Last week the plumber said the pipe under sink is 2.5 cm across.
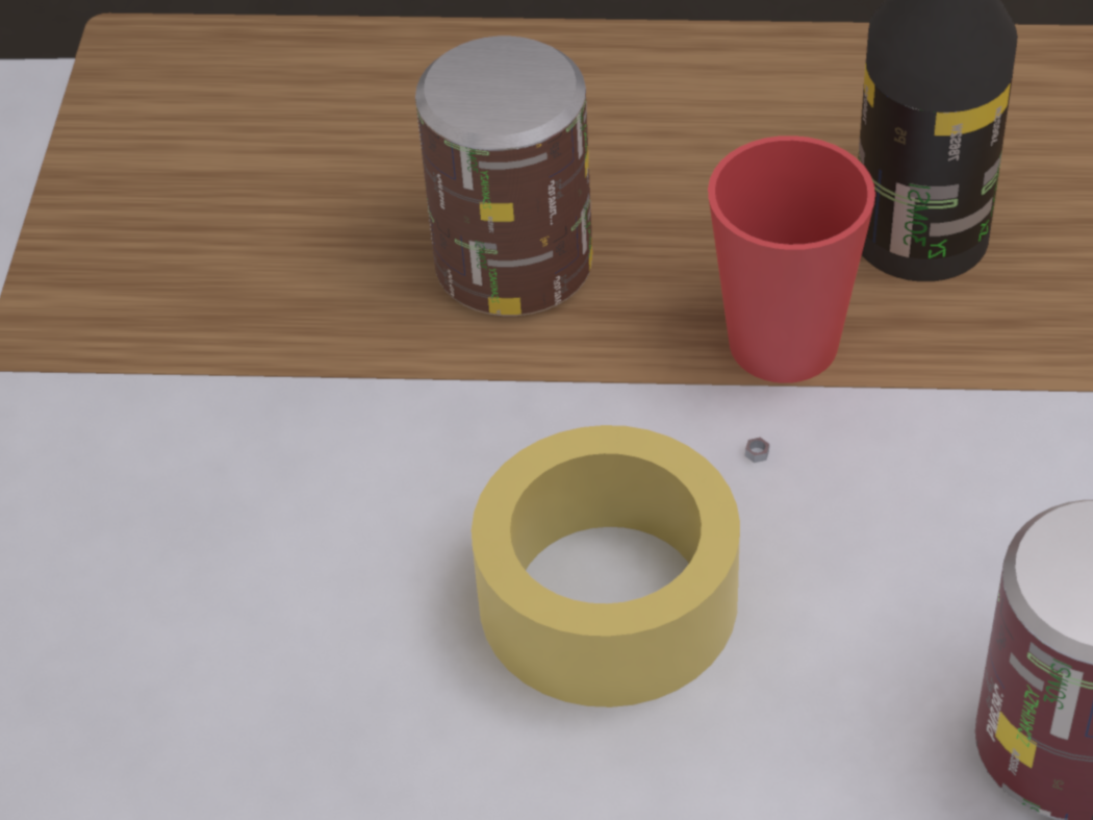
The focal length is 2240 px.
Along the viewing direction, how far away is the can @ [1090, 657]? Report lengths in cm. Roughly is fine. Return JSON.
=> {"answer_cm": 77}
